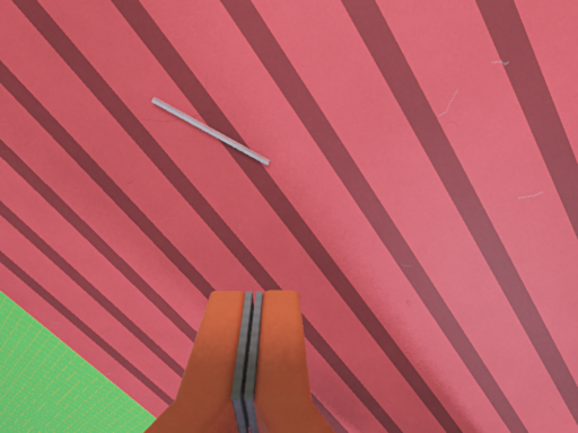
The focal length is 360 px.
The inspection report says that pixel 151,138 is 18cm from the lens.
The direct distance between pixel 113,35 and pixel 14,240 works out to 16cm.
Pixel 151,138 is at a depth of 18cm.
